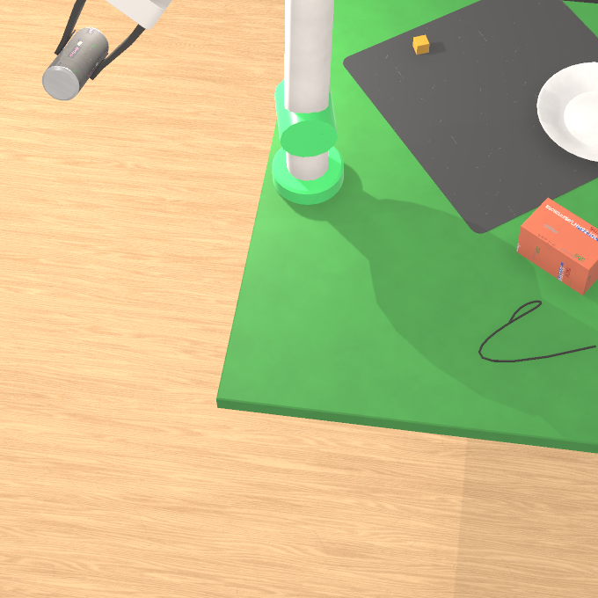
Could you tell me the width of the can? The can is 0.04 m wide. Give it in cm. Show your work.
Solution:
Physical size ≈ 4.0 cm, as given
There's nothing to calculate: the width is 4.0 cm.
